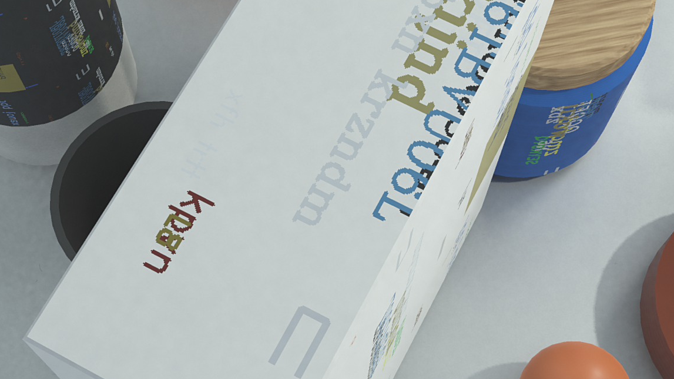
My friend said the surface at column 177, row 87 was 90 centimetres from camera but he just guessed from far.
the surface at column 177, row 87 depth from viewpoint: 52 centimetres.
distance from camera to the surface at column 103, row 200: 44 centimetres.
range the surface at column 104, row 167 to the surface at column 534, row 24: 18 centimetres.
